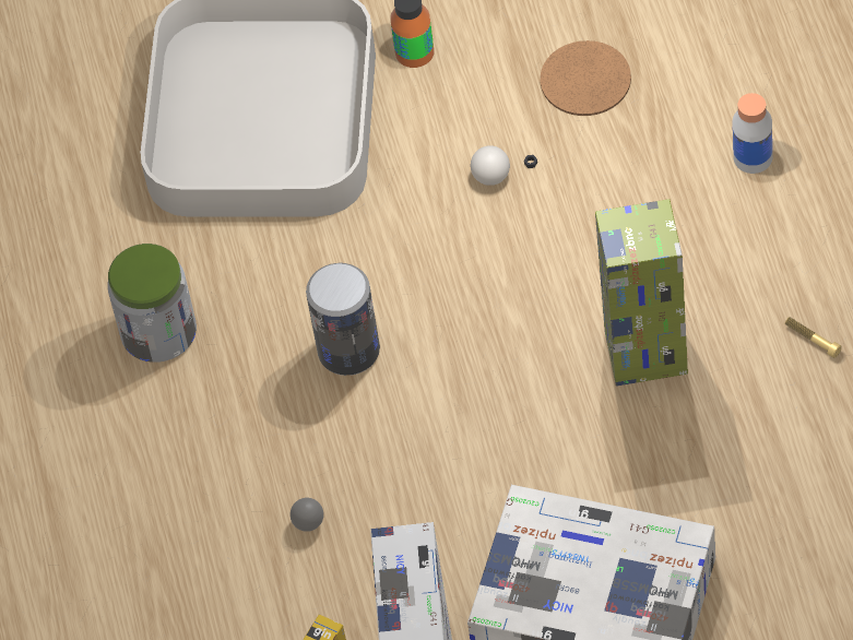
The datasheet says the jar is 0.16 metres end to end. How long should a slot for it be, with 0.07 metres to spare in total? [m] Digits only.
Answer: 0.23
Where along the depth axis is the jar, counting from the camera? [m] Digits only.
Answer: 4.92
